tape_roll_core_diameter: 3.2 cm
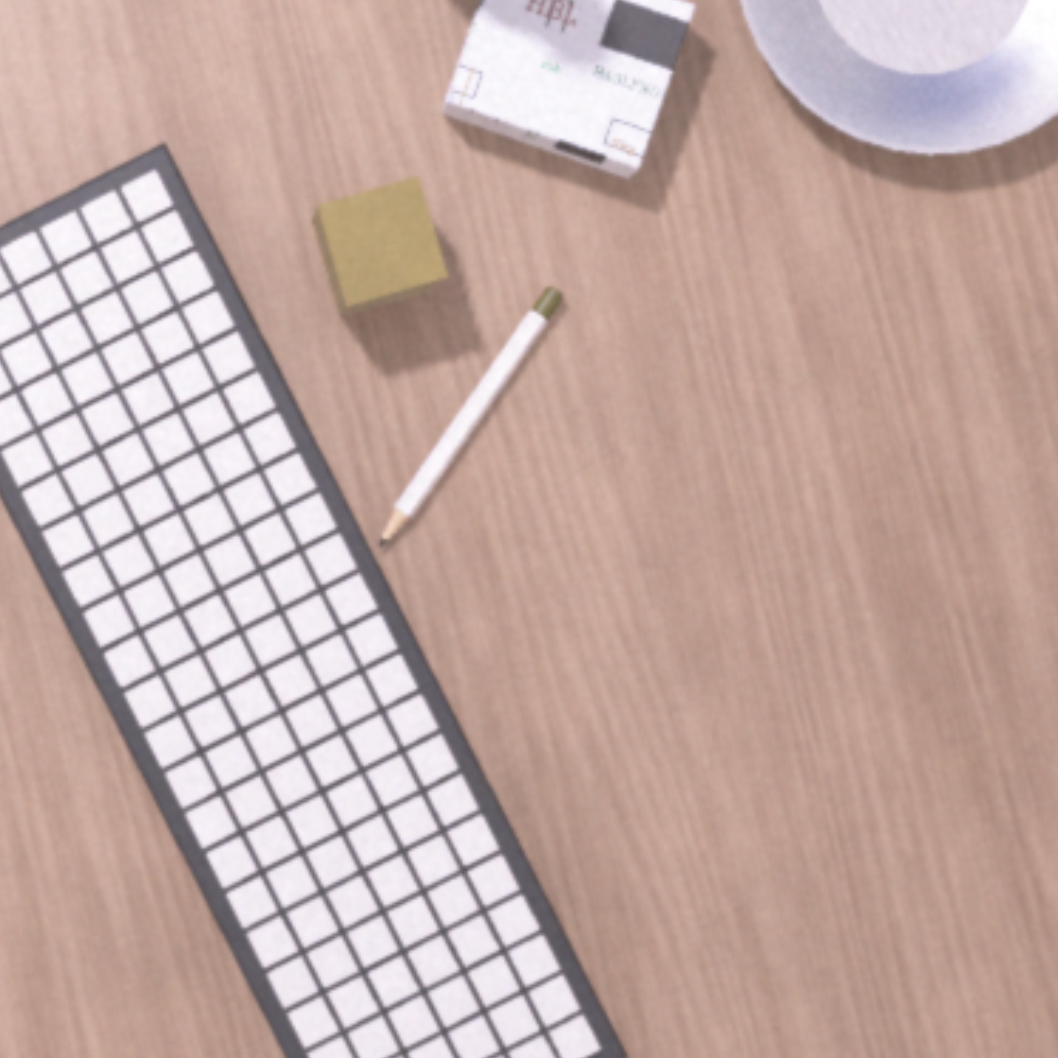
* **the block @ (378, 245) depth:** 116.1 cm.
